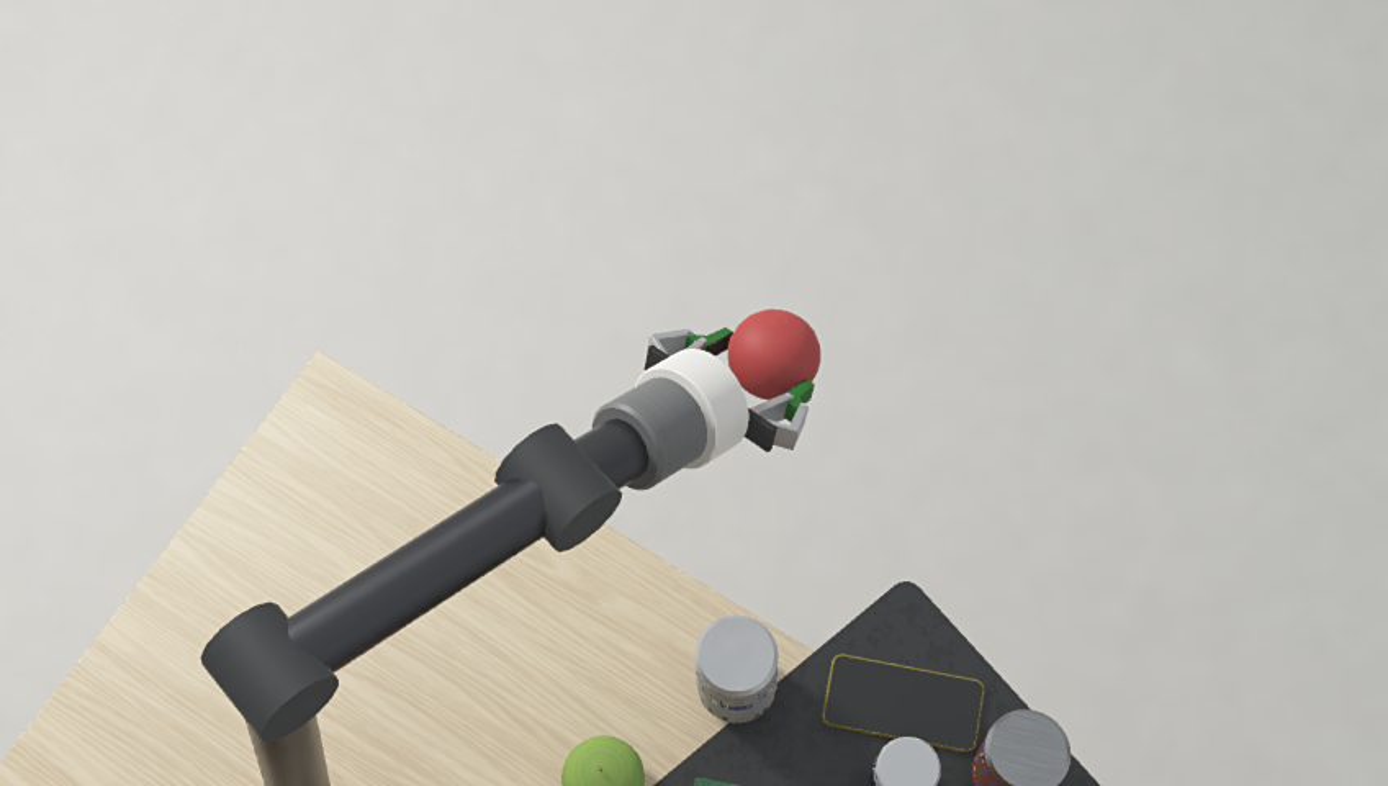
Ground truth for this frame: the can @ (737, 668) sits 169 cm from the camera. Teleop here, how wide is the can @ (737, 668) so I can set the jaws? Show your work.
Distance from the camera = 169.0 cm, as given
Opposite edges: (696, 669), (776, 669)
Size in the image = 776 - 696 = 80 px
Focal length ~ 1930 px
Physical size = distance from the camera * size in the image / focal length = 169.0 * 80 / 1930 = 7.0 cm
